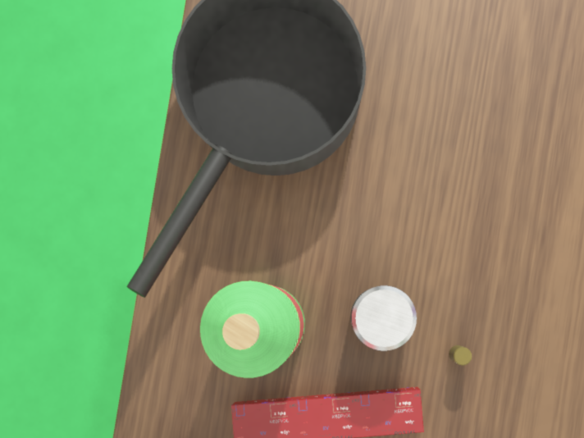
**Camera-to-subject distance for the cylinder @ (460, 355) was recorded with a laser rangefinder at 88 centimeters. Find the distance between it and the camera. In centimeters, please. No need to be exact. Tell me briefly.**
That's 88 centimeters.

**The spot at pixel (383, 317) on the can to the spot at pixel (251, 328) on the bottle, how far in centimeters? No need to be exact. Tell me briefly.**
It comes to 17 centimeters.

